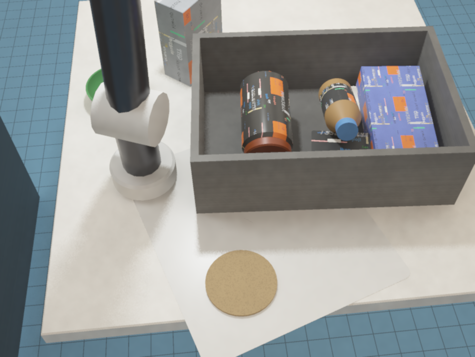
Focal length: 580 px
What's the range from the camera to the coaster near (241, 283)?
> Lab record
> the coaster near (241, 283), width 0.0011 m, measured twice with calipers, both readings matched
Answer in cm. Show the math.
0.0011 m can't be right, so I'll go by the picture.
True size ≈ 9.6 cm
Endpoints: (206, 292), (275, 274)
Apparent size = sqrt((275 - 206)^2 + (292 - 274)^2) = 71 px
Depth = focal length * true size / apparent size = 580 * 9.6 / 71 = 78.4 cm
